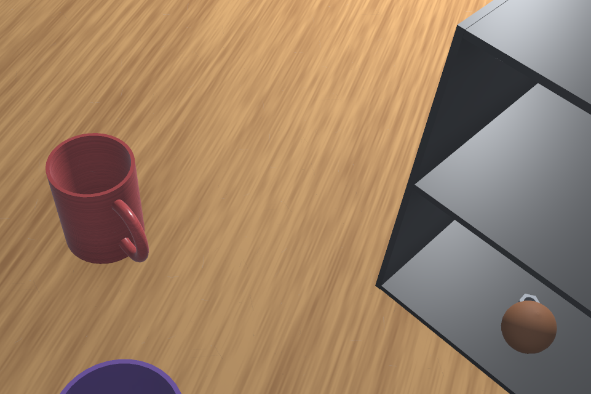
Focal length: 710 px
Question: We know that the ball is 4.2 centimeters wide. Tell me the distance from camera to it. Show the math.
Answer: Physical size ≈ 4.2 cm (from the question)
Opposite edges: (501, 327), (556, 327)
Size in the image = 556 − 501 = 55 px
Distance from the camera = focal length × physical size / size in the image = 710 × 4.2 / 55 = 54.2 cm
